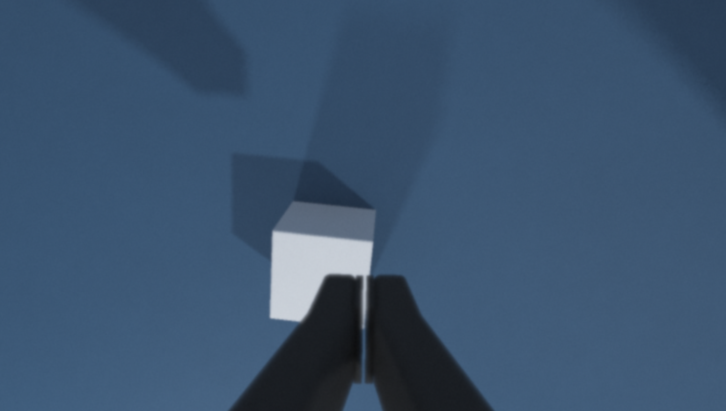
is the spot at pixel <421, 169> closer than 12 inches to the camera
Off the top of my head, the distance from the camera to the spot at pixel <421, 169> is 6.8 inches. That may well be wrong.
Yes
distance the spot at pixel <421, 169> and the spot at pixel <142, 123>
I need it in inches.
5.2 inches
